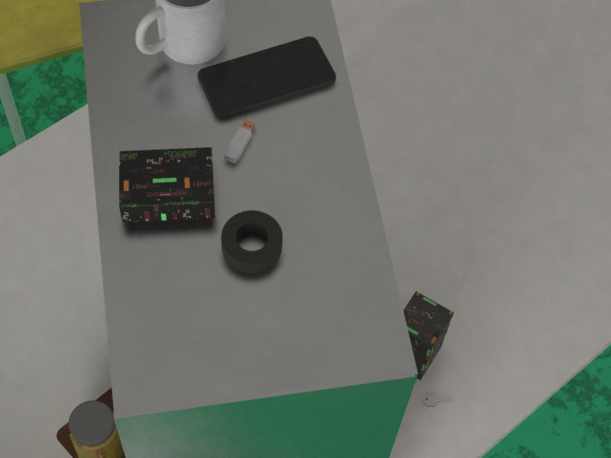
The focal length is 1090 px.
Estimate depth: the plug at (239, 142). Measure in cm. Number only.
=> 114.9
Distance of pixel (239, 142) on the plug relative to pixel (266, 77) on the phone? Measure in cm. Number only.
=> 9.2
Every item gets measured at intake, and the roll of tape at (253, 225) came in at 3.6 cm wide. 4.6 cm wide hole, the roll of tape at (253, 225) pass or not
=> yes
